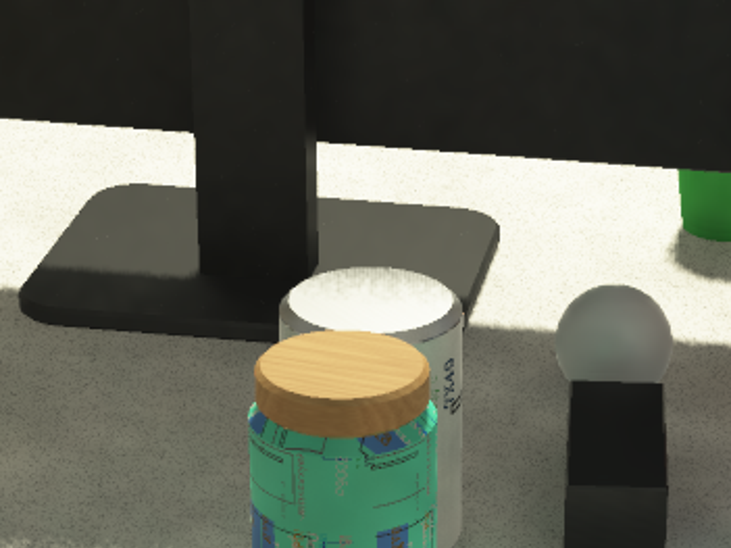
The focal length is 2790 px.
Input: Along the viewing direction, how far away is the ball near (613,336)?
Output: The depth is 4.2 feet.
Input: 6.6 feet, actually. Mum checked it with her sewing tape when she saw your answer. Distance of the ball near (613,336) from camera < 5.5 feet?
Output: Nope
